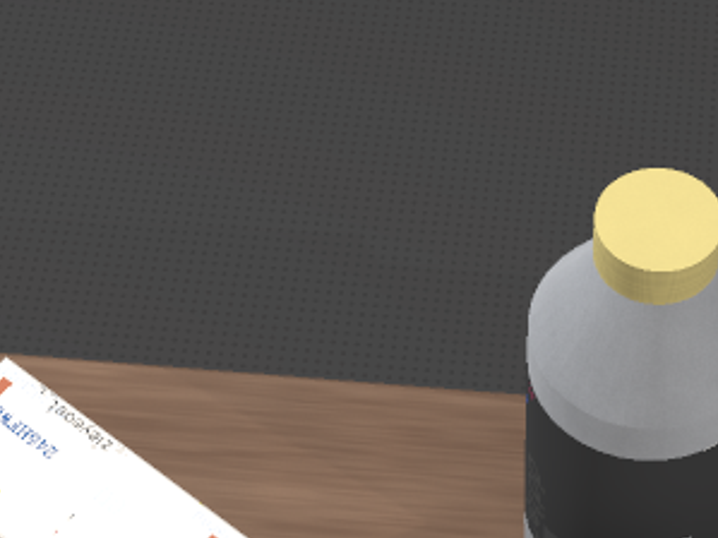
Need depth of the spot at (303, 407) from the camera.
26.8 inches
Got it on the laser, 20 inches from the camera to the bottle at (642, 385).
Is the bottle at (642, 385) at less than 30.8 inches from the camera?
Yes
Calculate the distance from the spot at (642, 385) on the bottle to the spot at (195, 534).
4.8 inches
